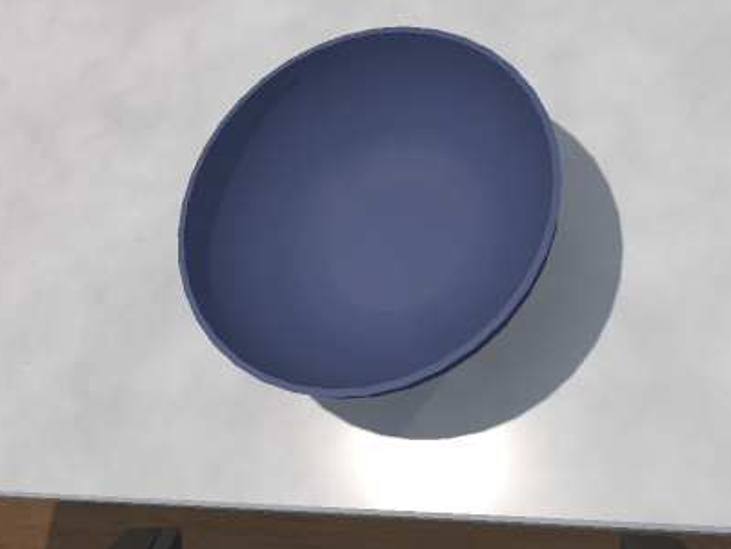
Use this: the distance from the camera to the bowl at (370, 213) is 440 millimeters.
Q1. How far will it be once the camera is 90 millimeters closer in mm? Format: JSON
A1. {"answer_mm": 350}

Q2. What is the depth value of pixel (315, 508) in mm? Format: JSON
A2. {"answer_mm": 395}

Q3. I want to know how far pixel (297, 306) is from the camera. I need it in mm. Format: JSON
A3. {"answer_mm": 425}

